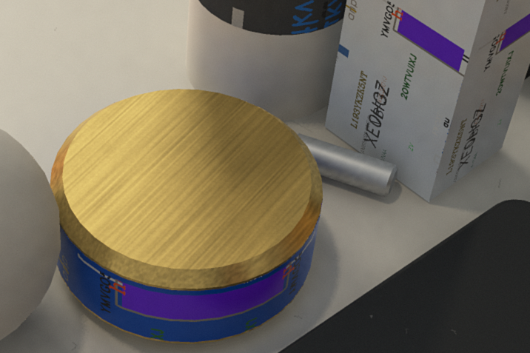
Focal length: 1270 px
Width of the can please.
about 8 centimeters
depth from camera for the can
about 38.3 centimeters
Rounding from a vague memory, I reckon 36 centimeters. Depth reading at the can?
about 38.3 centimeters
